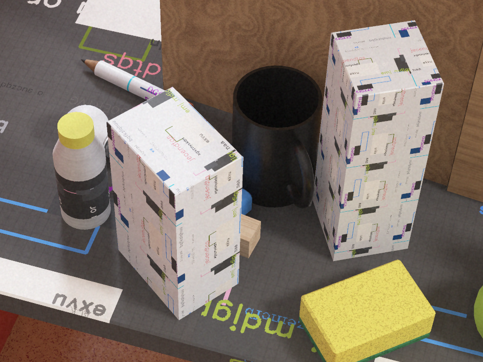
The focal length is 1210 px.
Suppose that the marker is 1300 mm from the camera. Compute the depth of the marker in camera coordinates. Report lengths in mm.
1300 mm
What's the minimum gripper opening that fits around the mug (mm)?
82 mm
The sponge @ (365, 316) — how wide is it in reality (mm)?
75 mm
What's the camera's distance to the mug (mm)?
1136 mm
